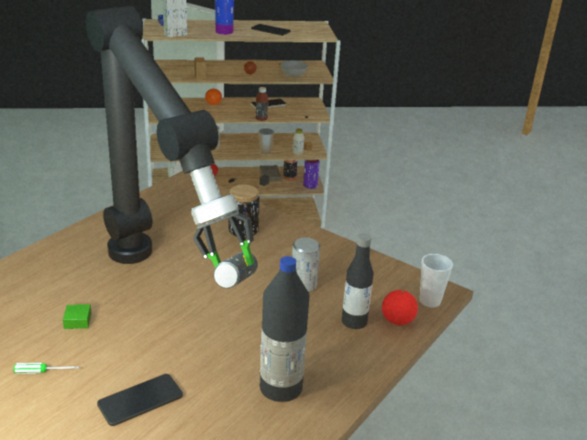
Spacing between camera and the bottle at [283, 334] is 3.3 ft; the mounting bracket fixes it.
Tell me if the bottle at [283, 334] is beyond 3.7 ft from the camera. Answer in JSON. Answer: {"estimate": false}
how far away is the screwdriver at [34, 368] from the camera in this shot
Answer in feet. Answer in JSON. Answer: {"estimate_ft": 3.6}
